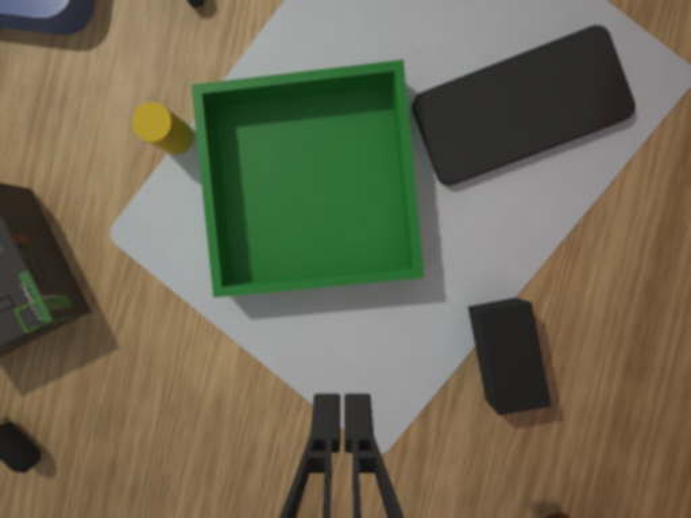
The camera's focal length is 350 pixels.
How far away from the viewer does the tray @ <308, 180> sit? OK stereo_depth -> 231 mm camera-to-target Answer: 231 mm
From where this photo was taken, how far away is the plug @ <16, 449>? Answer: ~231 mm
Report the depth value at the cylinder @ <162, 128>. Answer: ~208 mm
